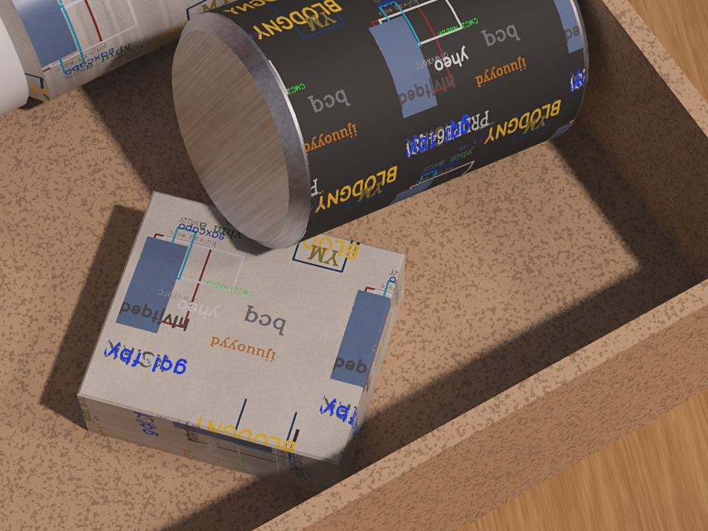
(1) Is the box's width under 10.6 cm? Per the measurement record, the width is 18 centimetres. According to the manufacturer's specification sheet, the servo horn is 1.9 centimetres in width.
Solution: No.
